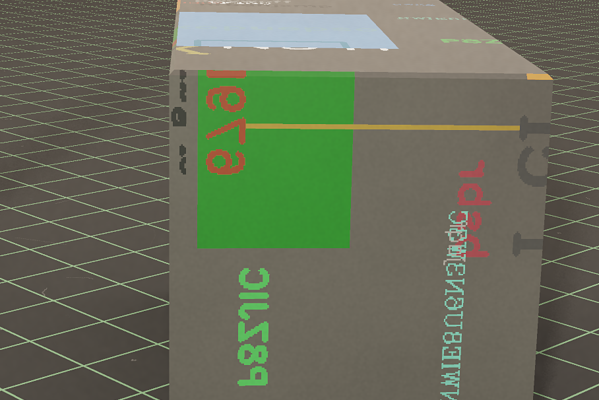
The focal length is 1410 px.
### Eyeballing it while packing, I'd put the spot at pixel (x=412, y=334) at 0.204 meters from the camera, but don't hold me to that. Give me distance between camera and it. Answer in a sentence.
Measured from the camera, the spot at pixel (x=412, y=334) is 0.243 meters away.

